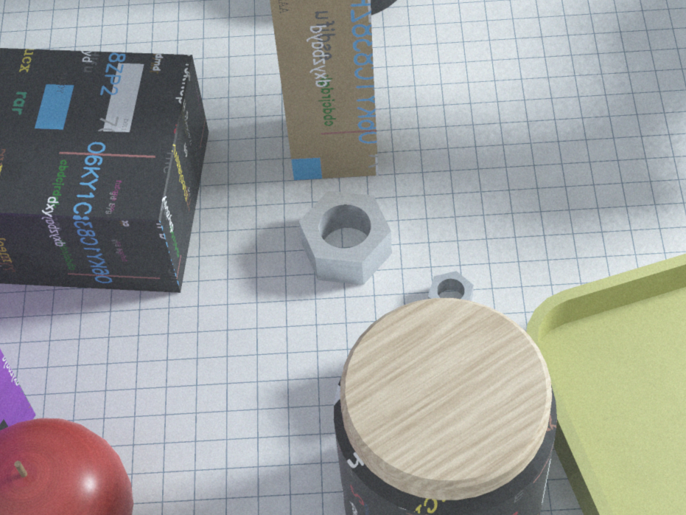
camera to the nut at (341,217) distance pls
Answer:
roughly 666 mm
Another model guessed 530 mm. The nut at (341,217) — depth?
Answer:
roughly 666 mm
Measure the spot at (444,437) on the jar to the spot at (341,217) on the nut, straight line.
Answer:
roughly 197 mm
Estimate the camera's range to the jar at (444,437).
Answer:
roughly 491 mm
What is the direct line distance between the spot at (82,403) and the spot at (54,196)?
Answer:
roughly 96 mm
